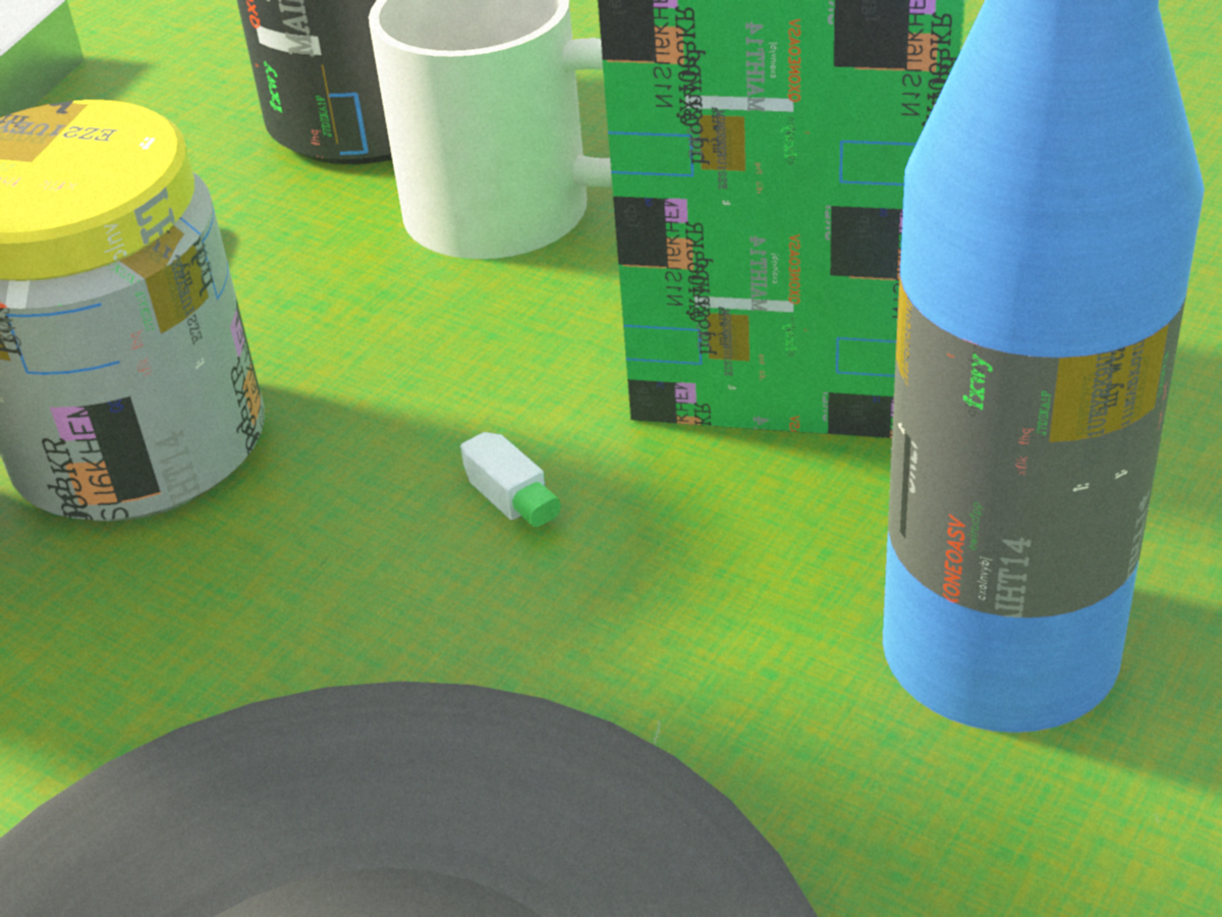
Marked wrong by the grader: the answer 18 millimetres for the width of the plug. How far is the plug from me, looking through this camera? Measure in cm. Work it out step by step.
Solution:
Real size ≈ 1.6 cm
Opposite edges: (490, 500), (528, 459)
Apparent size = √((528 − 490)² + (500 − 459)²) = 56 px
Focal length ≈ 1740 px
Depth = focal length × real size / apparent size = 1740 × 1.6 / 56 = 49.7 cm
